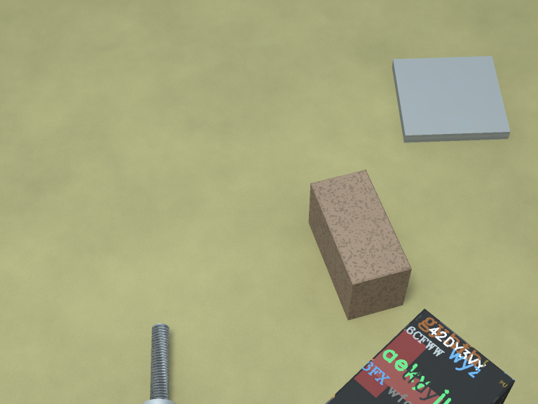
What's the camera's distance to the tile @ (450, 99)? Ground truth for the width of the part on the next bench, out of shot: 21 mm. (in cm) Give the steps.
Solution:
Actual size ≈ 7.0 cm
Endpoints: (397, 101), (502, 97)
Size in pixels = sqrt((502 - 397)^2 + (101 - 97)^2) = 105 px
Focal length ≈ 890 px
Depth = focal length * actual size / size in pixels = 890 * 7.0 / 105 = 59.3 cm
